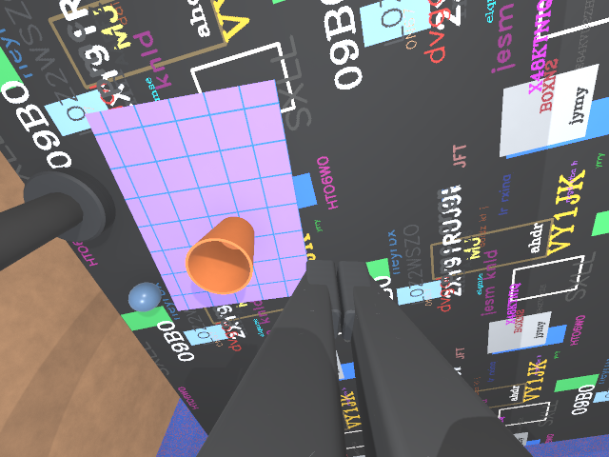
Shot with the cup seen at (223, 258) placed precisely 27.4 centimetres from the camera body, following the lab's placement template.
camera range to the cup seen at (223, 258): 27.4 centimetres
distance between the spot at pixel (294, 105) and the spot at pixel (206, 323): 27.7 centimetres
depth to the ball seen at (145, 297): 29 centimetres
